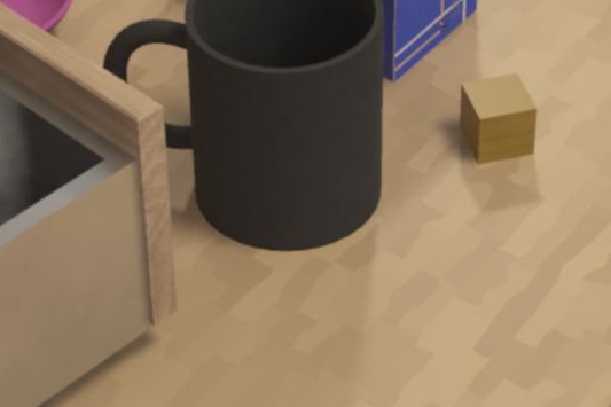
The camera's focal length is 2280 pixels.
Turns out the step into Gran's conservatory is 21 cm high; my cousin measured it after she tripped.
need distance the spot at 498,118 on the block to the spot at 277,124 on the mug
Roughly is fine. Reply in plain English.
Straight line: 11 cm.

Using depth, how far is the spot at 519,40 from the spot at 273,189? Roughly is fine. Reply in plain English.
18 cm

